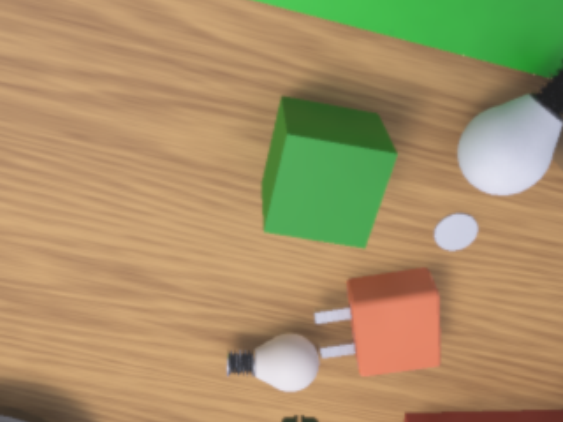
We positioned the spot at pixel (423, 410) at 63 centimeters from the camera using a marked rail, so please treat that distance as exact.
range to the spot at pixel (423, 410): 63 centimeters
